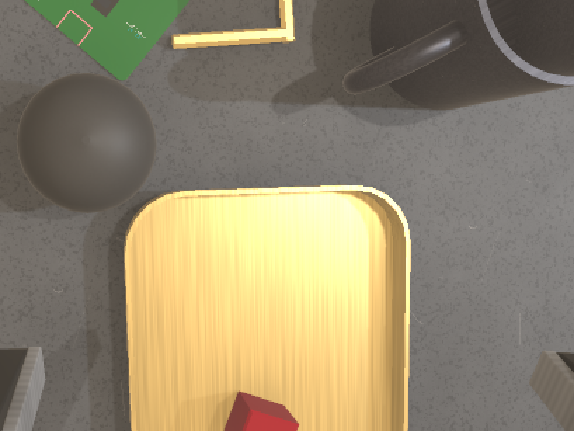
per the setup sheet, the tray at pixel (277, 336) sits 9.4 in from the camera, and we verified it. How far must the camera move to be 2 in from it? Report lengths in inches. 7.4 in
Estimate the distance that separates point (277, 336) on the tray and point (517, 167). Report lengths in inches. 5 in
